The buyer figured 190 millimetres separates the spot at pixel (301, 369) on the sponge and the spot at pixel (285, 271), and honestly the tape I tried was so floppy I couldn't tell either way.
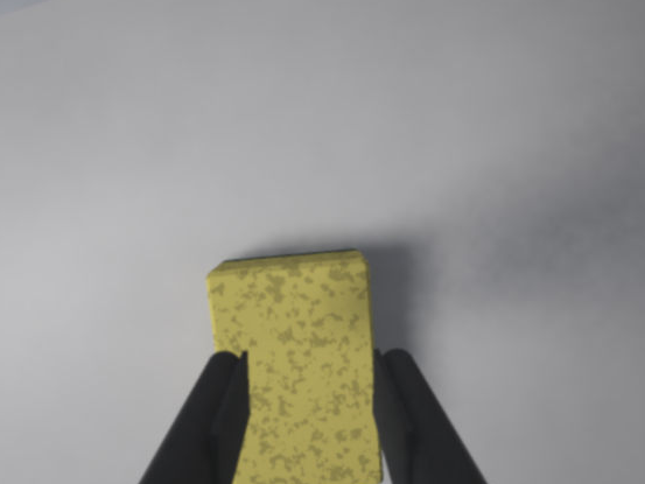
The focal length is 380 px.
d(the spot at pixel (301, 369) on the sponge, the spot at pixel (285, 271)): 44 millimetres
